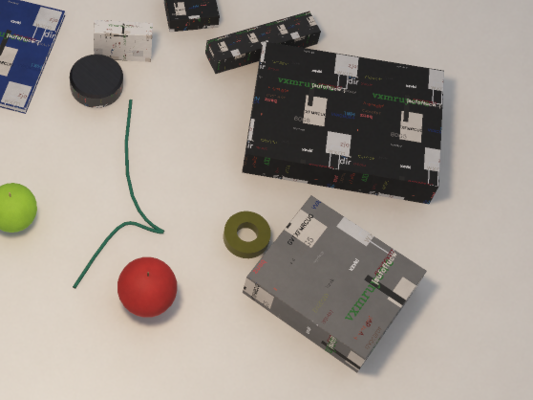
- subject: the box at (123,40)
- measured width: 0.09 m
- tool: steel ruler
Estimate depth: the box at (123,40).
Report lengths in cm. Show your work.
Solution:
Actual span = 9.0 cm (as stated)
Endpoints: (94, 39), (151, 42)
Apparent span = √((151 − 94)² + (42 − 39)²) = 57 px
Focal length ≈ 1060 px
Distance = focal length × actual span ÷ apparent span = 1060 × 9.0 ÷ 57 = 167.4 cm
